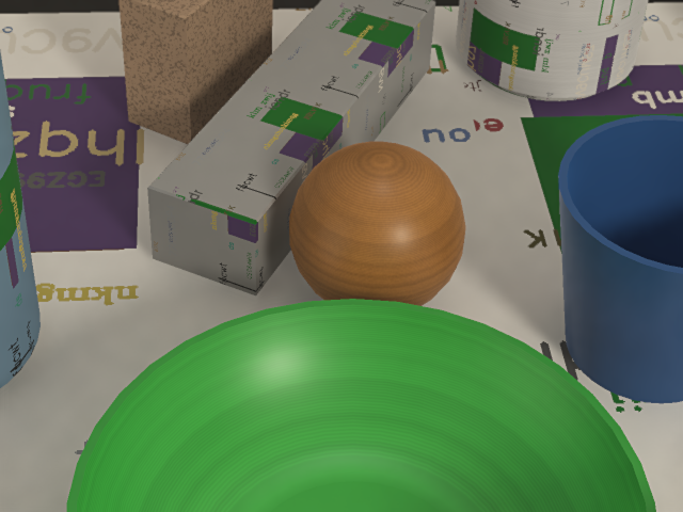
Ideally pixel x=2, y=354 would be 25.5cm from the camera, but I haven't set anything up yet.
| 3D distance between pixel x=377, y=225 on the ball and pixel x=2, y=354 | 14cm |
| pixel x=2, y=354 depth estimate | 49.7cm |
